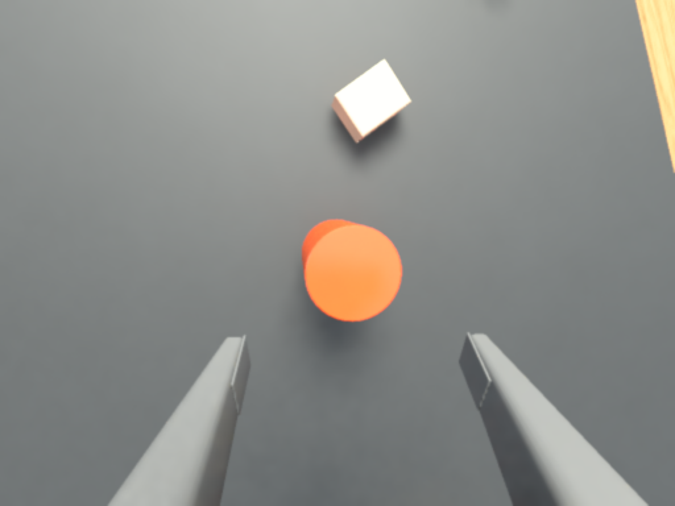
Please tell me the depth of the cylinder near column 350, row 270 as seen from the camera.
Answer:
About 179 millimetres
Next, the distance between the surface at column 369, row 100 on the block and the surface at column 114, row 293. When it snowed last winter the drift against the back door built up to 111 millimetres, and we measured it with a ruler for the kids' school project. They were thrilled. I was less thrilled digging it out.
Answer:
About 216 millimetres
